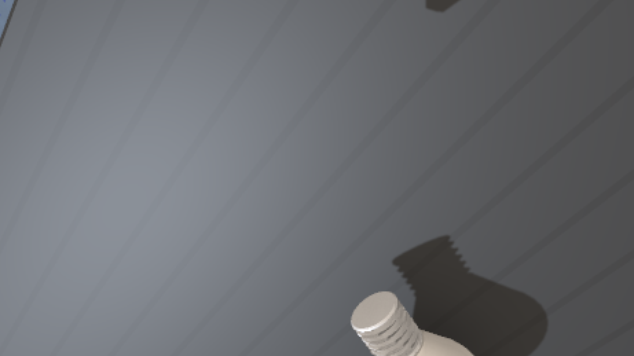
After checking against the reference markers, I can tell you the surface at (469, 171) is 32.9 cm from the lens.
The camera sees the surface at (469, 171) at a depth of 32.9 cm.
